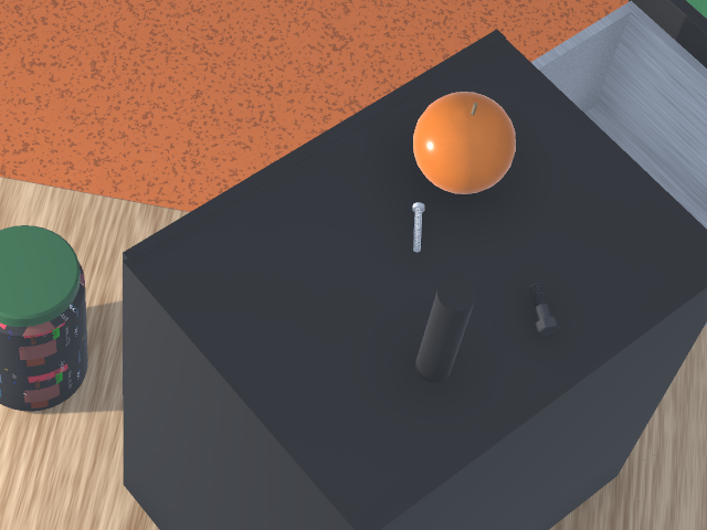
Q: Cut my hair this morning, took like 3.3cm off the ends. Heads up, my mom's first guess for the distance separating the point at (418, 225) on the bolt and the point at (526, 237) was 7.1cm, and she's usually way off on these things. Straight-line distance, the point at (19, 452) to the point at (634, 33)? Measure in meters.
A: 0.576m.
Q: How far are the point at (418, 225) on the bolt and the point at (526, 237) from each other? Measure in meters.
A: 0.072m.
